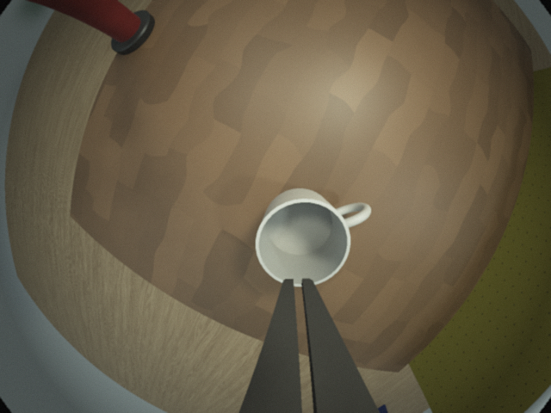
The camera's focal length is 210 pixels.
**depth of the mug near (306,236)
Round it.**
11 inches

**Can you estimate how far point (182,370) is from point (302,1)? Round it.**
106 inches

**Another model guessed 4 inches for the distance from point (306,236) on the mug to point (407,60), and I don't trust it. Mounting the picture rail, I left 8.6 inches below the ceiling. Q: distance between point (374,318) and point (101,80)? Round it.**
83 inches

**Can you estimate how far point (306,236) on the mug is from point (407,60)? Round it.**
12 inches

